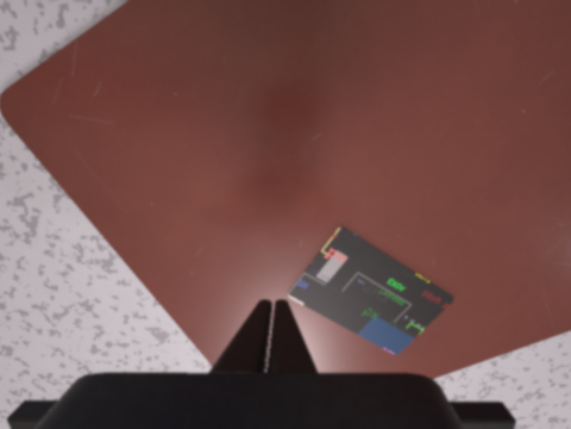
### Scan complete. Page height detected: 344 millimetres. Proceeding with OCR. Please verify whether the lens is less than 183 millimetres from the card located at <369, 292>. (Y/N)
Y

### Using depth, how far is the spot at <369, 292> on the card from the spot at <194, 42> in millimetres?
roughly 155 millimetres

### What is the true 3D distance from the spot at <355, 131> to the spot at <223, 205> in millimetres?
roughly 76 millimetres

